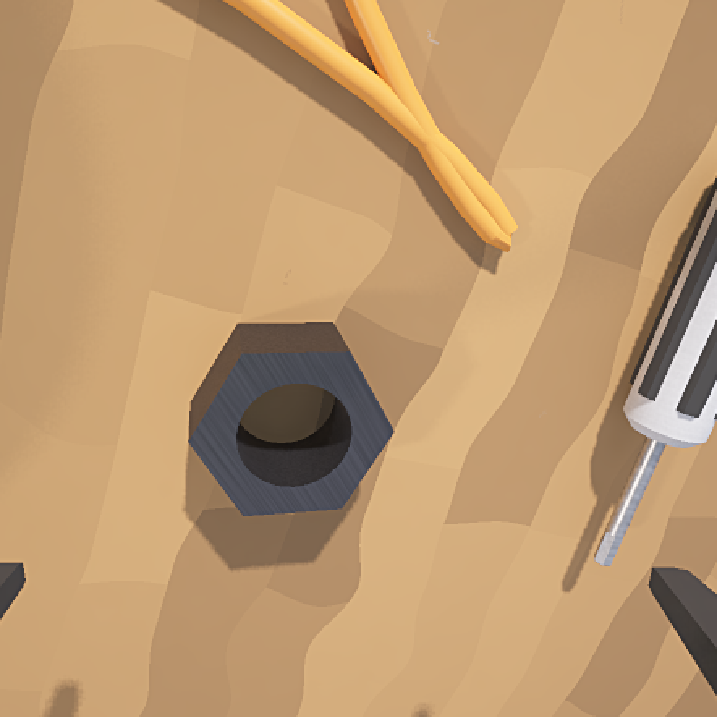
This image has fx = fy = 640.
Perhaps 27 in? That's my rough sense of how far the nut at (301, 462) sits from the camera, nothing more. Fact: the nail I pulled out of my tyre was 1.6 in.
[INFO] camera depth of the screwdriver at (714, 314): 5.9 in
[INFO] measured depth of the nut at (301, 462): 6 in
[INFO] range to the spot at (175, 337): 5.7 in
